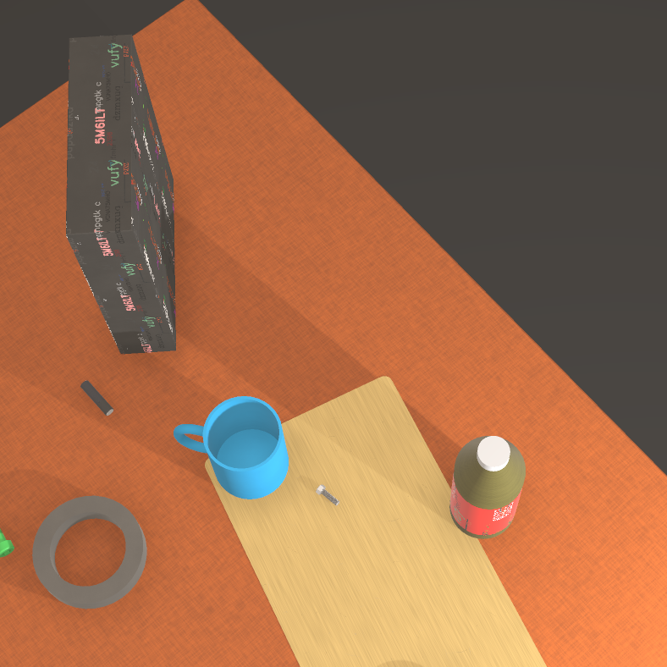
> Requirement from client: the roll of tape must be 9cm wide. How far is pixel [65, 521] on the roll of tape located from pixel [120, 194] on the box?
~36cm
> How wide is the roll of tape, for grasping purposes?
~11cm
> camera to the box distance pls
~132cm
